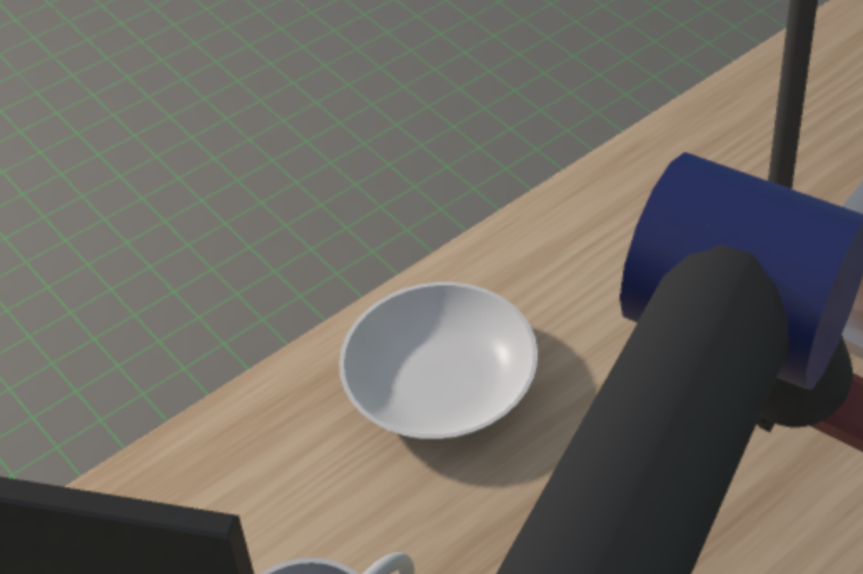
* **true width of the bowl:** 13 cm
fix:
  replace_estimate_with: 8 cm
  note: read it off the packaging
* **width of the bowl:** 8 cm
